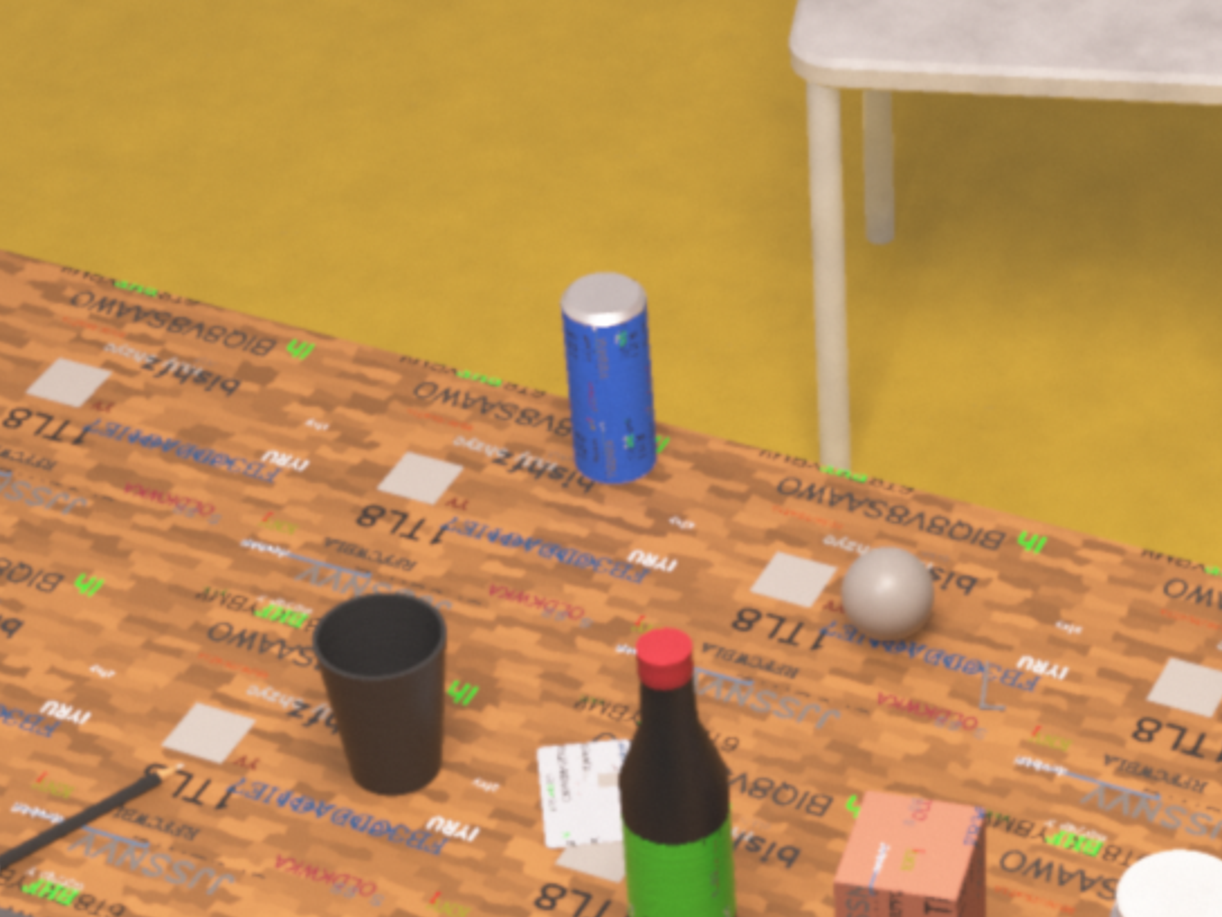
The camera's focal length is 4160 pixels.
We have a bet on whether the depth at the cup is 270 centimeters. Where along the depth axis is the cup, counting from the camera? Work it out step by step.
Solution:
Real span ≈ 11.7 cm
Edge pixels: (379, 594), (379, 794)
Span in the image = 794 - 594 = 200 px
Depth = focal length · real span / span in the image = 4160 · 11.7 / 200 = 243.4 cm
